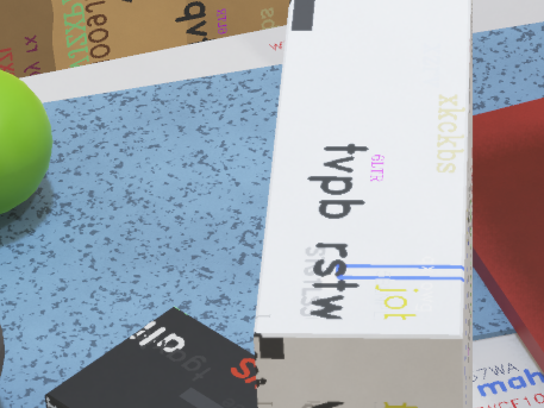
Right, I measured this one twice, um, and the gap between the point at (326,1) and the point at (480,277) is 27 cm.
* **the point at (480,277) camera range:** 95.8 cm.
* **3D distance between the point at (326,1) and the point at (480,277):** 27 cm.
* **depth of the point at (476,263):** 95.8 cm.
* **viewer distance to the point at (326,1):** 70.4 cm.
